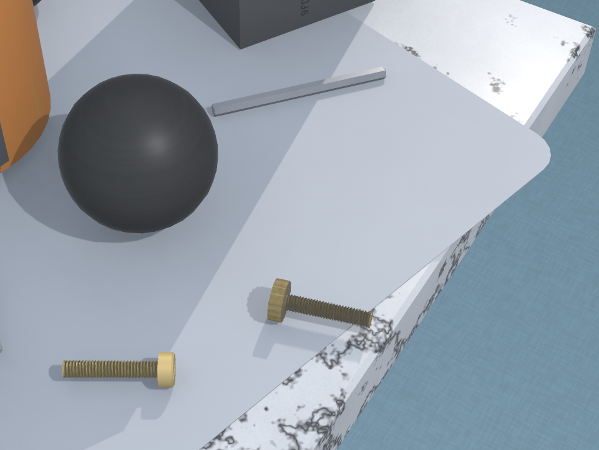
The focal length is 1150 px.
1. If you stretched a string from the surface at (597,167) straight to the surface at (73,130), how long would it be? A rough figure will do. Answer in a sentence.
Measured point to point, the surface at (597,167) and the surface at (73,130) are 139 centimeters apart.
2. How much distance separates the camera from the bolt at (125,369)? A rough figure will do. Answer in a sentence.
Measured from the camera, the bolt at (125,369) is 37 centimeters away.
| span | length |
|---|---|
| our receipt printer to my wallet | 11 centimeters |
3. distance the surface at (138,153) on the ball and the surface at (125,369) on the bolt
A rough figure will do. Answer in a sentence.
The vector from the surface at (138,153) on the ball to the surface at (125,369) on the bolt has a length of 7 centimeters.
